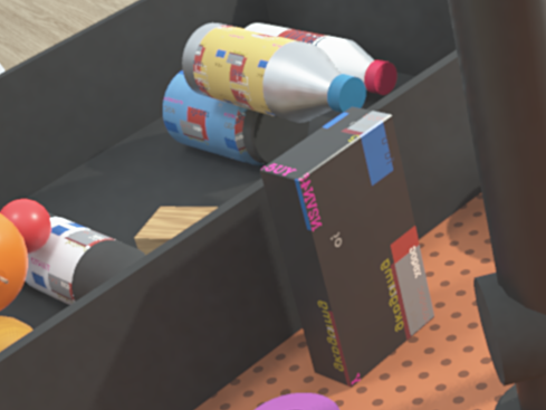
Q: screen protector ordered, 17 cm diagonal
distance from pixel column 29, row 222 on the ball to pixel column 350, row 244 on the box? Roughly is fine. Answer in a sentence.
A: Taking depth into account, pixel column 29, row 222 on the ball and pixel column 350, row 244 on the box are 28 cm apart.
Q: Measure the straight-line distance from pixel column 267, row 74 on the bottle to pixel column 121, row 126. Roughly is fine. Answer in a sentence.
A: From pixel column 267, row 74 on the bottle to pixel column 121, row 126 it is 28 cm.
